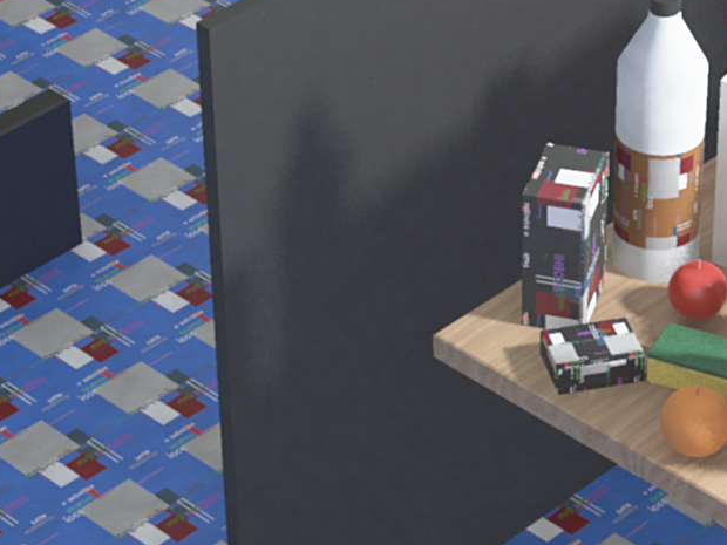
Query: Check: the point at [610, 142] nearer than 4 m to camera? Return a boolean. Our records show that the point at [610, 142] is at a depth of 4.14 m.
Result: false
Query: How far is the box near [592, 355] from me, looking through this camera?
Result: 3.33 m
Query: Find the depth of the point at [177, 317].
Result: 4.81 m
